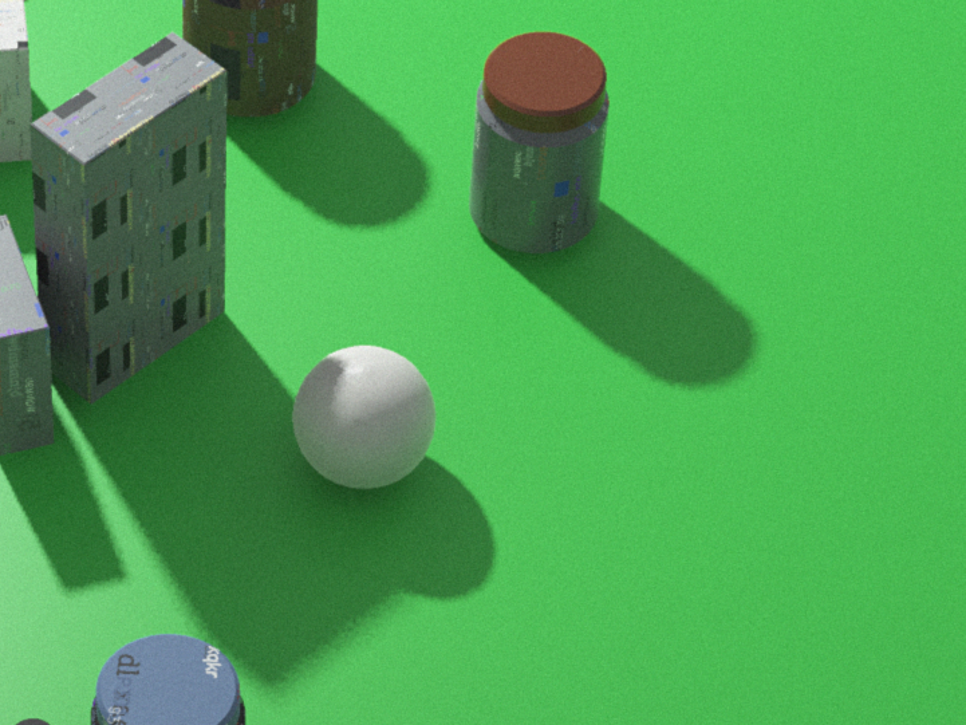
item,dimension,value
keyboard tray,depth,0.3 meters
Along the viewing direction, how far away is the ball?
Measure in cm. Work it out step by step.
Physical size ≈ 6.5 cm
Endpoints: (300, 385), (426, 448)
Size in pixels = √((426 - 300)² + (448 - 385)²) = 141 px
Focal length ≈ 4170 px
Depth = focal length × physical size / size in pixels = 4170 × 6.5 / 141 = 192.2 cm
